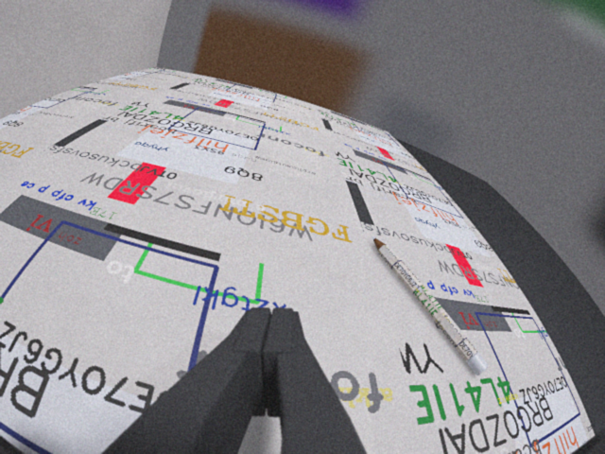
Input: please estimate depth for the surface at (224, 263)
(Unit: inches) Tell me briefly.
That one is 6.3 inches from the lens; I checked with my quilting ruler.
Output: Depth: 6.3 inches.
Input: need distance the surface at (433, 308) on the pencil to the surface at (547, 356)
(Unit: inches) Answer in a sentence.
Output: It comes to 6.4 inches.
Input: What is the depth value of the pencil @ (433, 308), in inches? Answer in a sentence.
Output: The camera is 6.9 inches from the pencil @ (433, 308).
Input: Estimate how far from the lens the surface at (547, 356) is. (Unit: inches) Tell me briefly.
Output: 6.9 inches.
